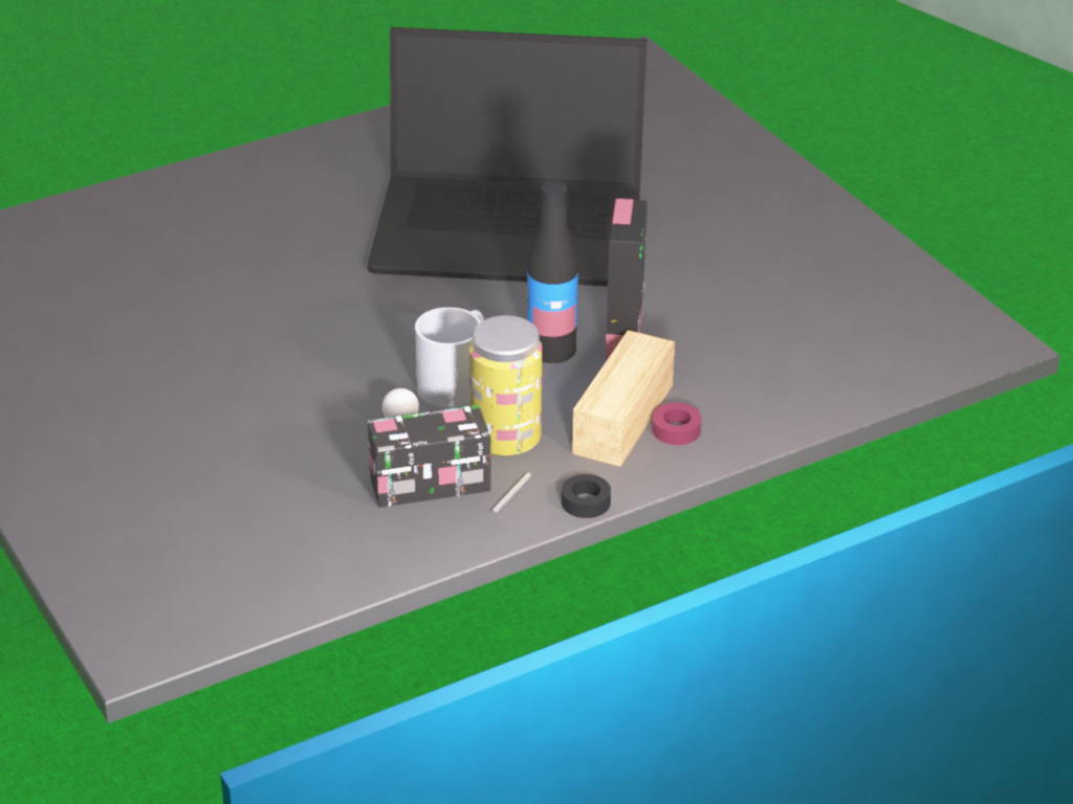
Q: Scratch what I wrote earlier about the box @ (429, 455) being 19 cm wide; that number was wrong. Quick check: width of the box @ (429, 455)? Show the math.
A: Depth: about 260.2 cm
Edges: (369, 464), (489, 447)
Size in the image = sqrt((489 - 369)^2 + (464 - 447)^2) = 121 px
Focal length: about 2340 px
Physical size = depth * size in the image / focal length = 260.2 * 121 / 2340 = 13.5 cm
